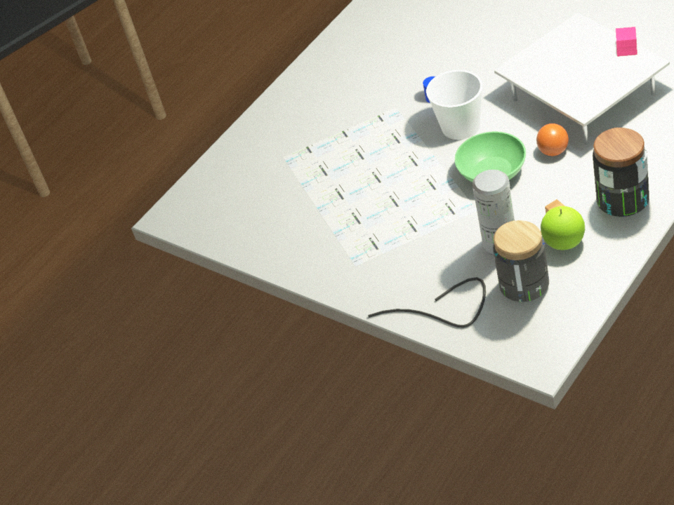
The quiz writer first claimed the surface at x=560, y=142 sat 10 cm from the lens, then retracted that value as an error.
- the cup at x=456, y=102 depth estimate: 241 cm
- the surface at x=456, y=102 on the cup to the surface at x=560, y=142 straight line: 21 cm
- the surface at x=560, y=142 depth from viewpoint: 228 cm
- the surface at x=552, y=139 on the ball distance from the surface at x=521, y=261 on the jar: 30 cm
